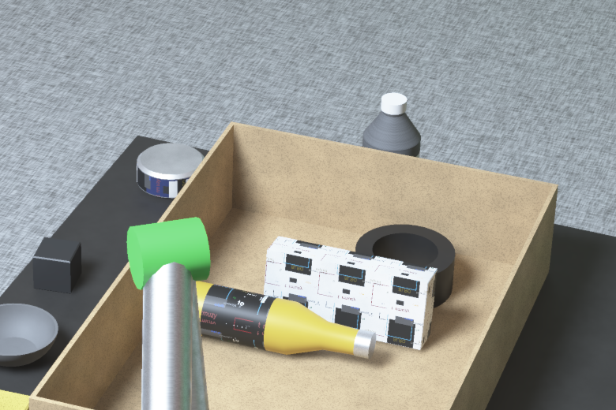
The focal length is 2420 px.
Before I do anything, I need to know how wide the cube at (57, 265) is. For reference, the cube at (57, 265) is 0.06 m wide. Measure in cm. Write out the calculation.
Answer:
Real span ≈ 6.0 cm (your figure)
No estimate is needed, so the answer is 6.0 cm.
